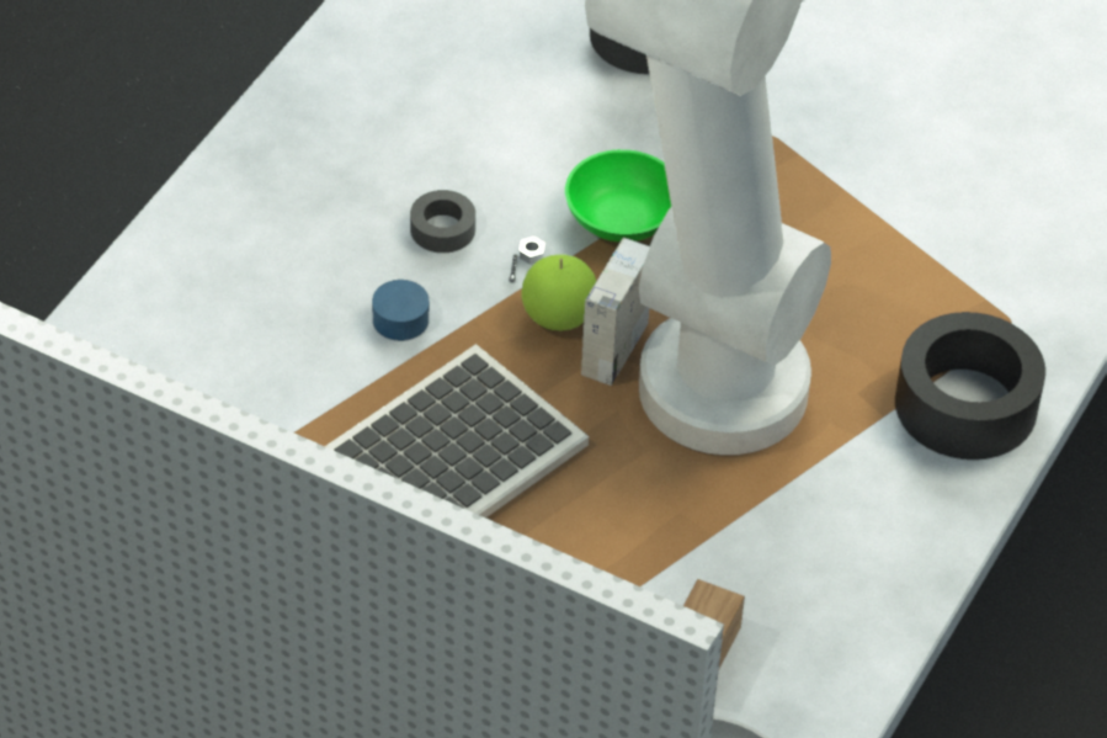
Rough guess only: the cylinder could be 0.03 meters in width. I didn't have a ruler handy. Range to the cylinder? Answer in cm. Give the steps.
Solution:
Physical size: about 4.5 cm
Edge pixels: (372, 310), (429, 310)
Size in the image = 429 - 372 = 57 px
Focal length: about 3380 px
Distance from the camera = focal length * physical size / size in the image = 3380 * 4.5 / 57 = 266.8 cm
